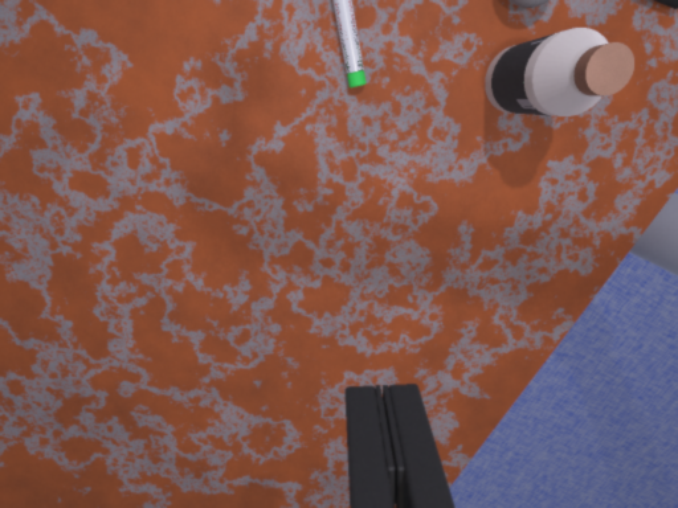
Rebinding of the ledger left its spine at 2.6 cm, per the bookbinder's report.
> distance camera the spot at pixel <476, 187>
around 41 cm
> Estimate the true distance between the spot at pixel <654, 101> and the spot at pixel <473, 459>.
around 136 cm
